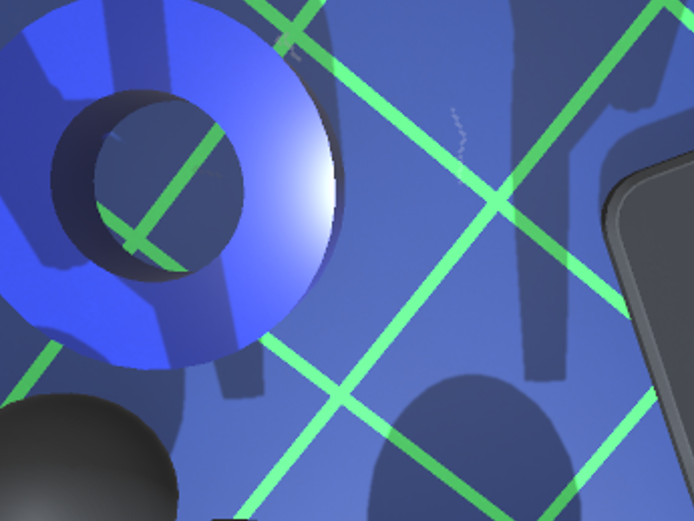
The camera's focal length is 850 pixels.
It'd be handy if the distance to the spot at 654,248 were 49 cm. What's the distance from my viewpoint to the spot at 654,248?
15.3 cm
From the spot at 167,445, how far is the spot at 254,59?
7.8 cm
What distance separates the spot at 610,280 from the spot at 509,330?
2.2 cm
